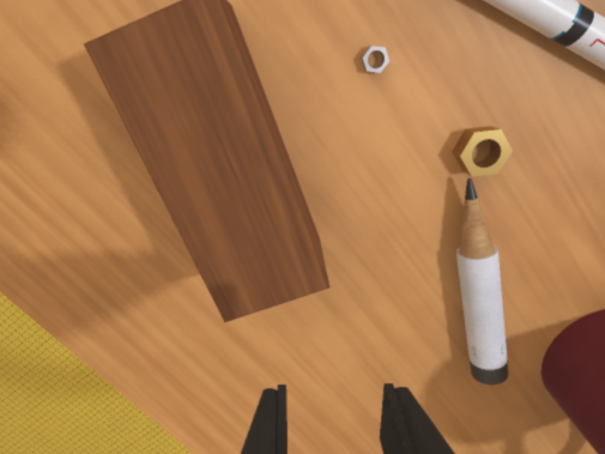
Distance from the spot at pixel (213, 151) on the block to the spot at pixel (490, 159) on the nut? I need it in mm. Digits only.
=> 125
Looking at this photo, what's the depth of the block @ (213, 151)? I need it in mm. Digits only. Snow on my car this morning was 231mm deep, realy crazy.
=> 142
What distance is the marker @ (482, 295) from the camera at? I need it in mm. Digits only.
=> 207
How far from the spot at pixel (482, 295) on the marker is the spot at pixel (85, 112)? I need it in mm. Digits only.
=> 198
